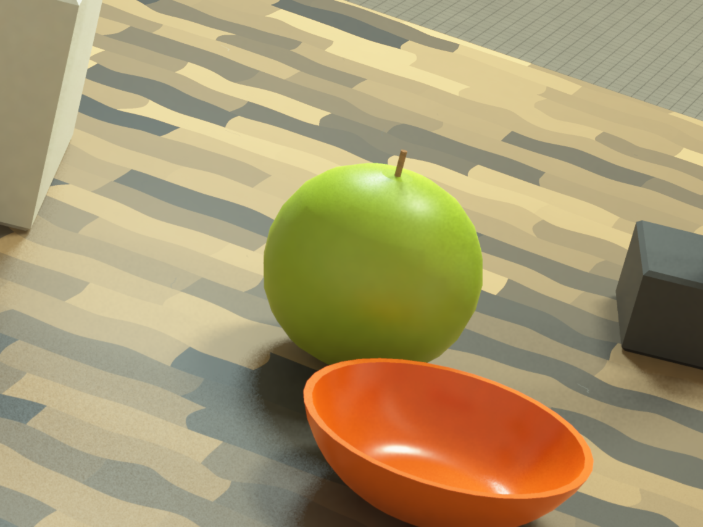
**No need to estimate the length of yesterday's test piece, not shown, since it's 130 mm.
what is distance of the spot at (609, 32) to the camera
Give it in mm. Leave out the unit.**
5020

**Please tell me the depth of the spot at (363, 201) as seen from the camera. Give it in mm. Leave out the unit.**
1061

